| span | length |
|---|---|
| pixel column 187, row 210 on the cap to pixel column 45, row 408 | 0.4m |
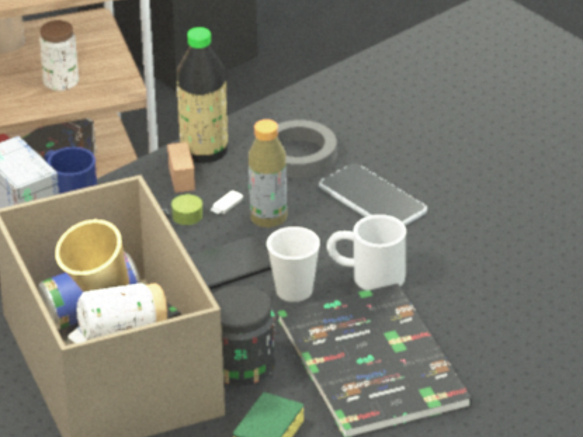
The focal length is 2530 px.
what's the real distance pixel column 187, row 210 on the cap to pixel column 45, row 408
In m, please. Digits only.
0.4

